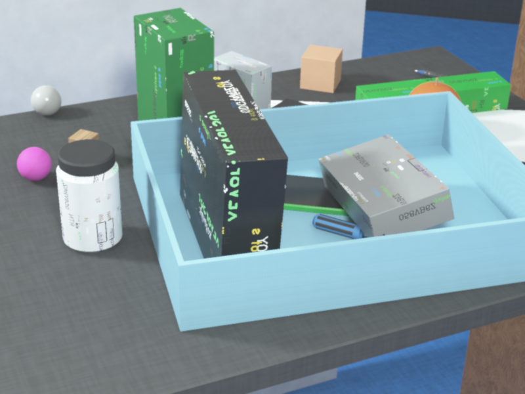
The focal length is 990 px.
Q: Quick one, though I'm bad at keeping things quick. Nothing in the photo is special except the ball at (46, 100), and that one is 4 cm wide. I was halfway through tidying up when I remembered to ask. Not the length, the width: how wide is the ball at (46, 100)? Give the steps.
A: True size = 4.0 cm (as stated)
So the width is 4.0 cm.
